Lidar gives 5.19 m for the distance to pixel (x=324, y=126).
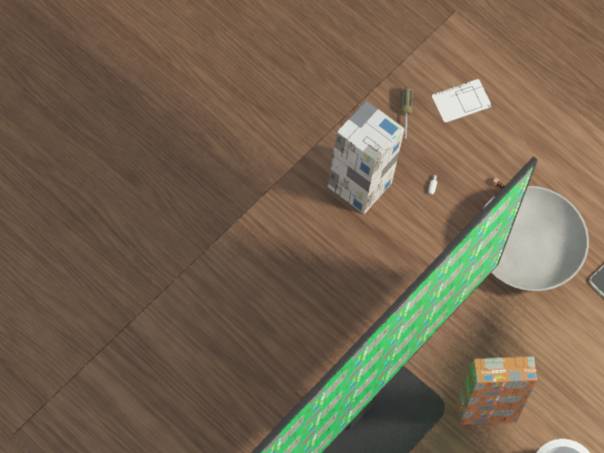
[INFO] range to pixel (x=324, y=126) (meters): 5.19
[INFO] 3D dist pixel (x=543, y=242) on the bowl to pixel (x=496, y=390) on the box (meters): 0.44
